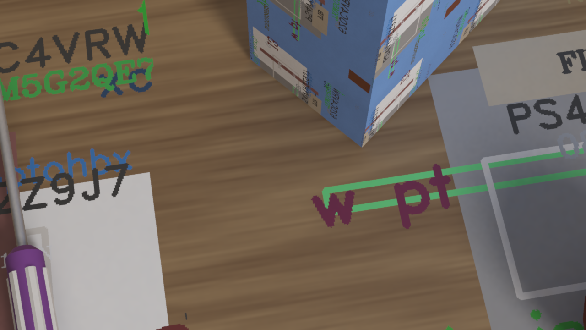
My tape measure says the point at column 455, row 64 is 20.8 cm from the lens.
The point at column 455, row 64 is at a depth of 20.8 cm.
